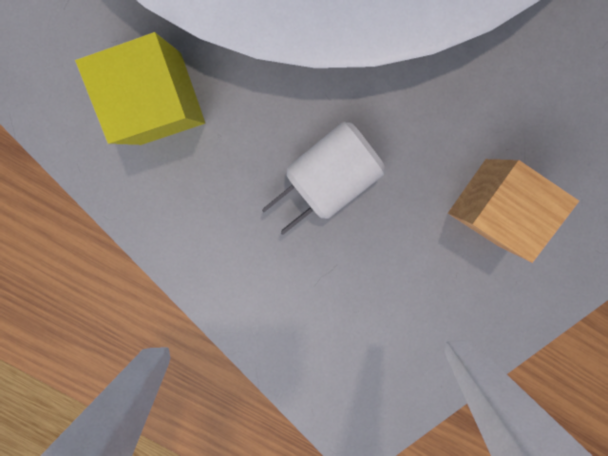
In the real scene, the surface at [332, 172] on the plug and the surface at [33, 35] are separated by 14.1 cm, point to point.
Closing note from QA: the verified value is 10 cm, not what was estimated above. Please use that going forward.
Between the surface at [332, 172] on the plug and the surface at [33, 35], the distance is 10 cm.
